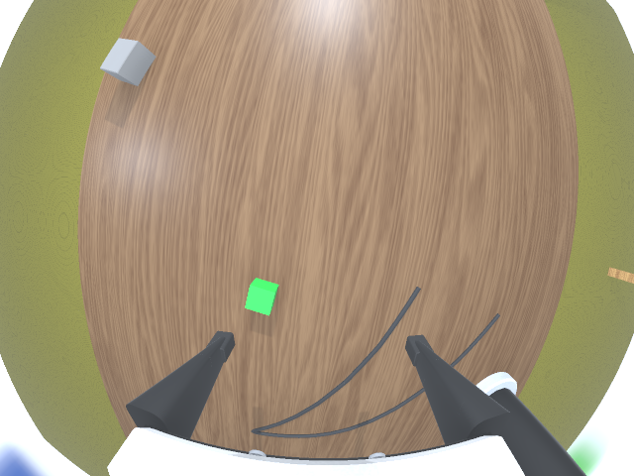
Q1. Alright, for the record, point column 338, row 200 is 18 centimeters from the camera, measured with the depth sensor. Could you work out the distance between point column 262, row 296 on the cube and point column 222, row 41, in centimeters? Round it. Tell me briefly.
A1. It comes to 22 centimeters.

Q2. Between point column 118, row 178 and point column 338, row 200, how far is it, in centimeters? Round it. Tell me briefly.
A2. 20 centimeters

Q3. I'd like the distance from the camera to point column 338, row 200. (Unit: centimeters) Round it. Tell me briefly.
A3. From what you told me, 18 centimeters.

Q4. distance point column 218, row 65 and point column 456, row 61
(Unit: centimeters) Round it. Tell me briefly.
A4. It comes to 21 centimeters.

